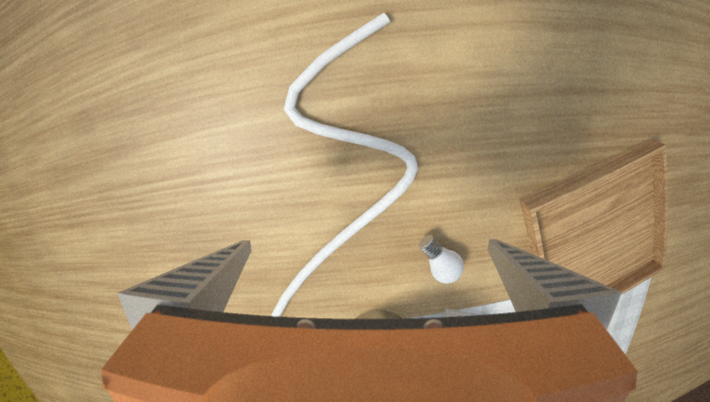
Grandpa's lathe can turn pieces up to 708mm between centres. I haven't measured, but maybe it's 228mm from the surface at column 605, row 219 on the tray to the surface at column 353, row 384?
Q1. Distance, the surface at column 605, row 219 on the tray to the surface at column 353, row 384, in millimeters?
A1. Looks like 262mm.

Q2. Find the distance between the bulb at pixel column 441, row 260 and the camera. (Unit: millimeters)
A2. Roughly 216mm from the viewpoint.

